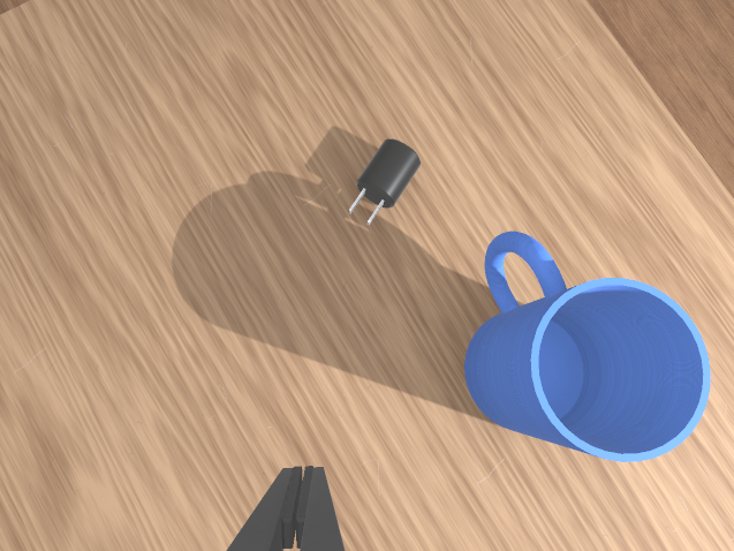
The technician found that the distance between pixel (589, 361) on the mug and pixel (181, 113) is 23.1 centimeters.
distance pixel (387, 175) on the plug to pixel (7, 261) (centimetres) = 18.5
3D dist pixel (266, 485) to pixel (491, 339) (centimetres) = 12
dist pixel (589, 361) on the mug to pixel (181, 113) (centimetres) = 23.1
